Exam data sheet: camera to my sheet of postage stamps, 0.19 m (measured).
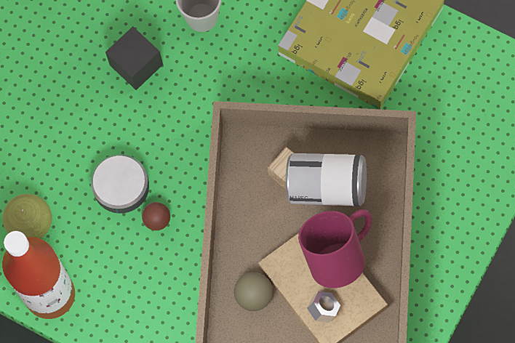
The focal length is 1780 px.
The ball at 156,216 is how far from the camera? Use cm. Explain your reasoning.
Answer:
Actual size ≈ 4.1 cm
Edges: (142, 216), (169, 216)
Apparent size = 169 - 142 = 27 px
Depth = focal length · actual size / apparent size = 1780 · 4.1 / 27 = 270.3 cm
